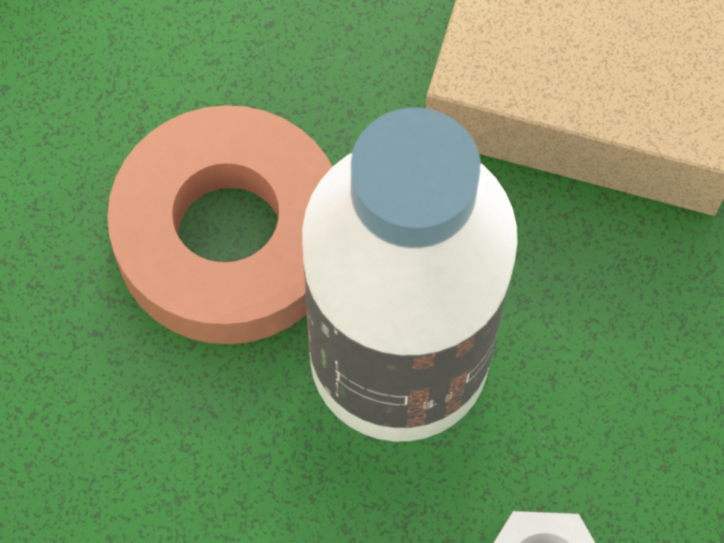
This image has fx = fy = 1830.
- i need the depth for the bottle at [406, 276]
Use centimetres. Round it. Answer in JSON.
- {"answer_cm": 44}
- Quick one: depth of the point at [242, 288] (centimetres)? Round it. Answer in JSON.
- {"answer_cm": 54}
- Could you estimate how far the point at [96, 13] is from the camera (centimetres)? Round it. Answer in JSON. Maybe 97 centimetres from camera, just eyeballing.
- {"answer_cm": 59}
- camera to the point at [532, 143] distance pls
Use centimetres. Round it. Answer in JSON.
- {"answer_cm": 56}
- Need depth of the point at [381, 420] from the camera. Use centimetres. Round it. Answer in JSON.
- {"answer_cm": 52}
